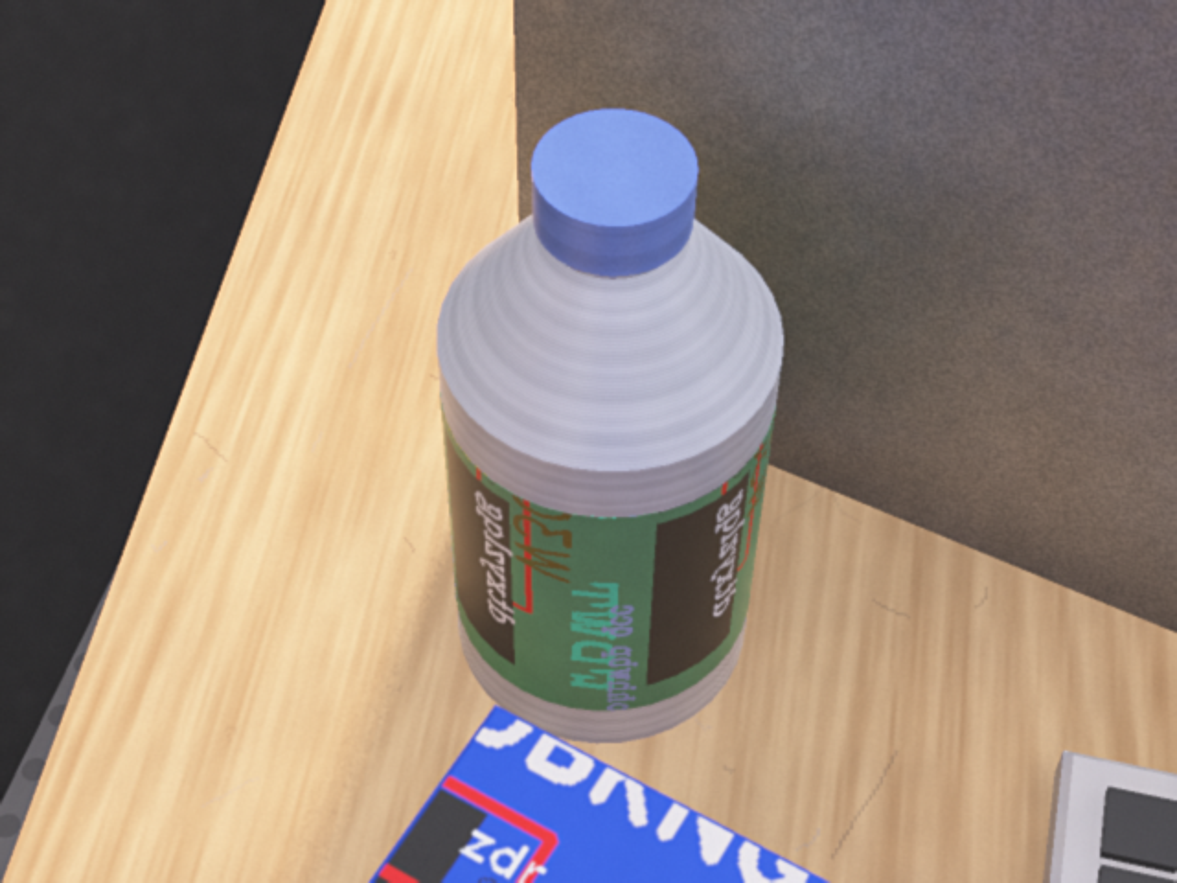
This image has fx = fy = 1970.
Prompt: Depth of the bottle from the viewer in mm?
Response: 369 mm

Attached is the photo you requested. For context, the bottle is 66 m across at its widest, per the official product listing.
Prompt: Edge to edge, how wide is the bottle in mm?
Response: That 66 m doesn't fit this picture. I'd estimate 66 mm.

